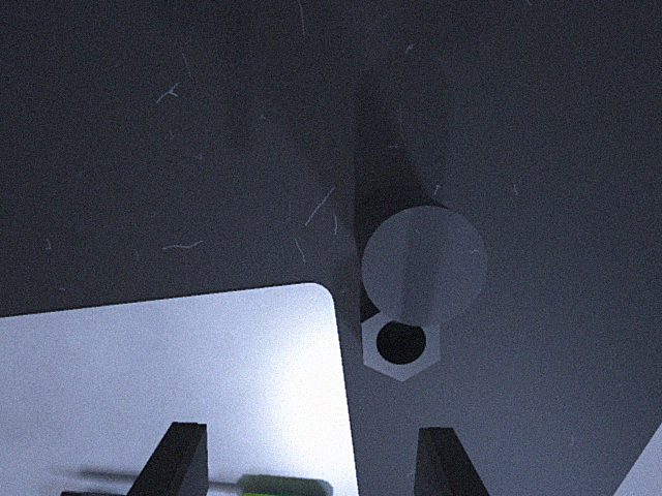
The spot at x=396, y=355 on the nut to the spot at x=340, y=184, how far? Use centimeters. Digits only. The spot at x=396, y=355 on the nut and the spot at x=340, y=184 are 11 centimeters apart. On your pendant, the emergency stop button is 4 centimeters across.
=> 11
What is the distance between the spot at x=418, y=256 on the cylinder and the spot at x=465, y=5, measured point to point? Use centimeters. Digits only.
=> 15
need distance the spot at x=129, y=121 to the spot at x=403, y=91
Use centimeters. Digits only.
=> 15.7
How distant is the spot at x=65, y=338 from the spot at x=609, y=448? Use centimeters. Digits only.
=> 36.8
